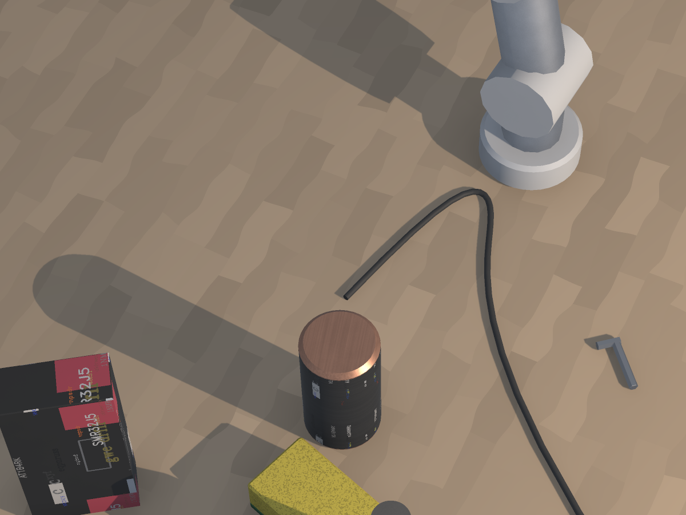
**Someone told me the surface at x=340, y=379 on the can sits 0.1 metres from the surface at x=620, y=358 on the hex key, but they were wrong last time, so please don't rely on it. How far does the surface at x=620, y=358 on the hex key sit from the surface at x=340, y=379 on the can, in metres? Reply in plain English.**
I get 0.3 metres.

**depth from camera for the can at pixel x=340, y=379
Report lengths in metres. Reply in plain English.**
1.4 metres from the camera.

